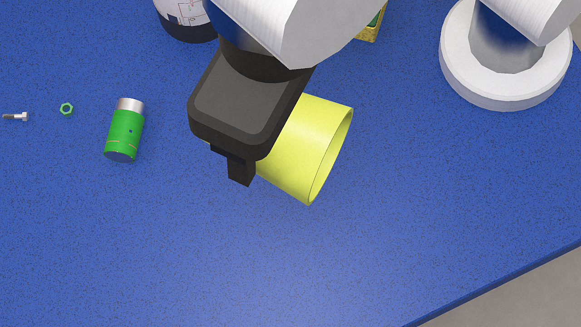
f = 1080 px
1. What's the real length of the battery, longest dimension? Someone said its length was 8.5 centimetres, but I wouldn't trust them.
6.7 centimetres
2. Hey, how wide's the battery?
3.2 centimetres
